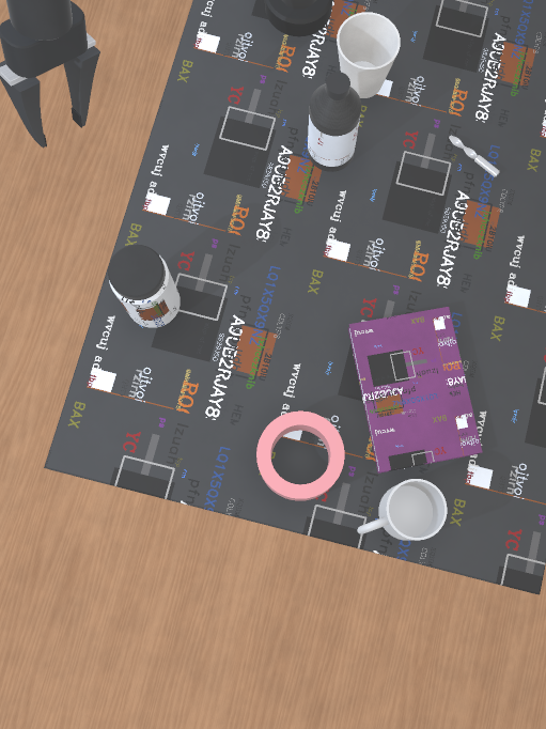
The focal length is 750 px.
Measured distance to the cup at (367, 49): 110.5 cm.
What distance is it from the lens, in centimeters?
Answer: 110.5
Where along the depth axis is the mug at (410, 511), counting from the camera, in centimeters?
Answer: 97.3
